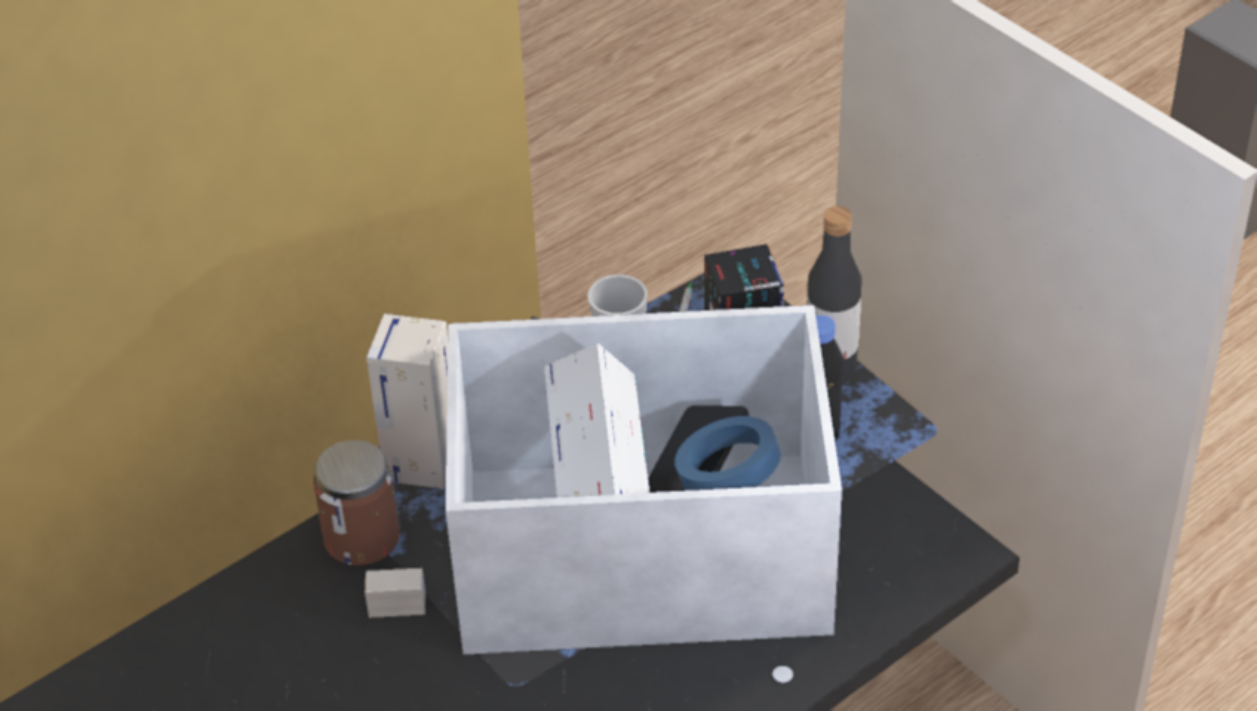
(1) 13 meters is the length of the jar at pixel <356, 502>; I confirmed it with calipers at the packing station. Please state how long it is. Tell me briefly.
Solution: I think there's been a mix-up: it looks like 0.13 meters, not 13 meters.
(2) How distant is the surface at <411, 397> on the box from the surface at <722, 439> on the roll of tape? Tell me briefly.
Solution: Roughly 0.33 meters in a straight line.
